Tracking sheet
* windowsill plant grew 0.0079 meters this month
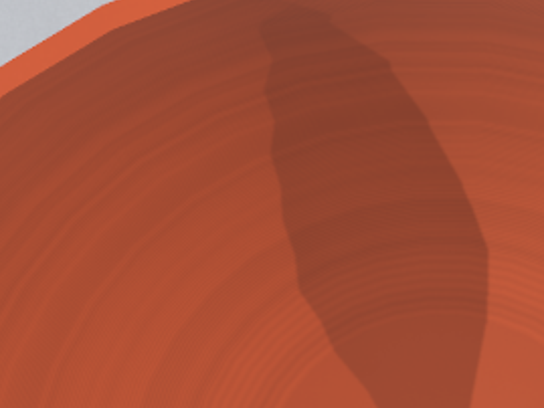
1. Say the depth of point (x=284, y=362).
The camera is 0.19 meters from point (x=284, y=362).
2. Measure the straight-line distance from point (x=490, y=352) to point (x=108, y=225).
It comes to 0.07 meters.
